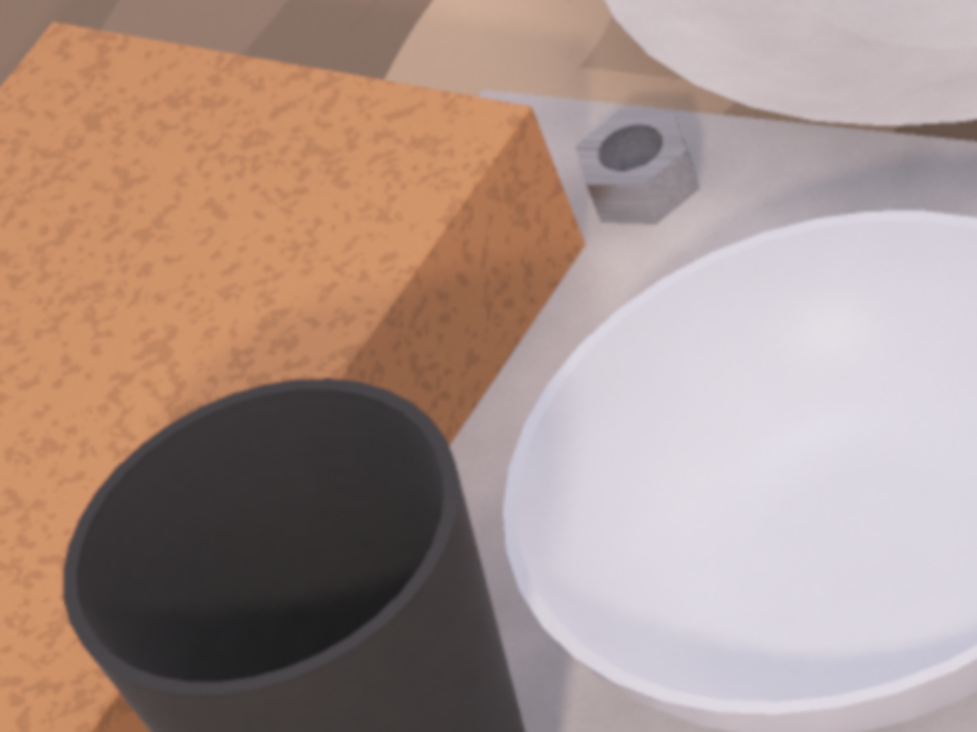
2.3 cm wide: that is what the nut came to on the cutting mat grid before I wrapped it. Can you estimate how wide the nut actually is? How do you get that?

True size = 2.3 cm (from the question)
There's nothing to calculate: the width is 2.3 cm.
